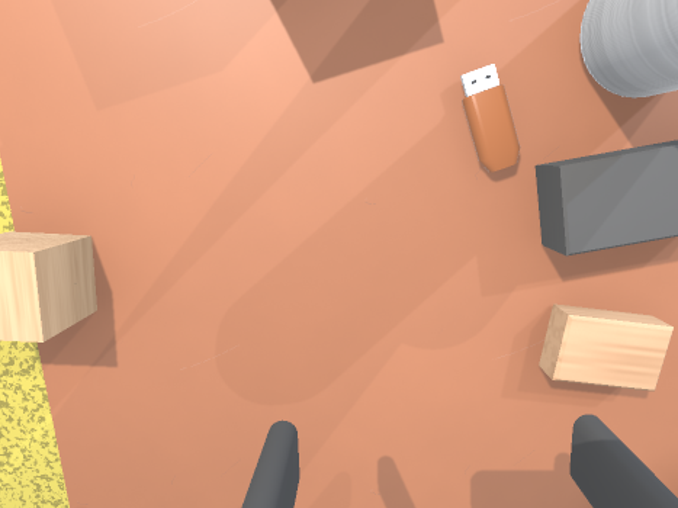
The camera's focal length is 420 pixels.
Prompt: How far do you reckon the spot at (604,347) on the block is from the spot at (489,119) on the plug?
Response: 11.4 cm.

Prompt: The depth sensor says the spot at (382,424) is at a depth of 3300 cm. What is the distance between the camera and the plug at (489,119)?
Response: 17.3 cm.

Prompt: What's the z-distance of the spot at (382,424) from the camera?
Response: It looks closer to 21.6 cm, so I'd double-check that 3300 cm.

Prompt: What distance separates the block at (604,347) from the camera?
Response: 18.5 cm.

